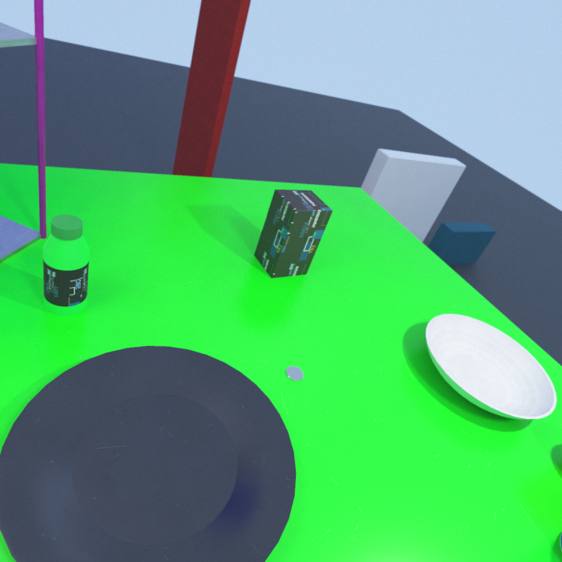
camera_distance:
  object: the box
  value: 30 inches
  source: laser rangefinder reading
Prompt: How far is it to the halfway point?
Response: 15 inches

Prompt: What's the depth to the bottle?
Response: 21.6 inches

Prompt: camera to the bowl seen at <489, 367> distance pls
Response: 31.1 inches

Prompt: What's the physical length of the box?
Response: 6.7 inches

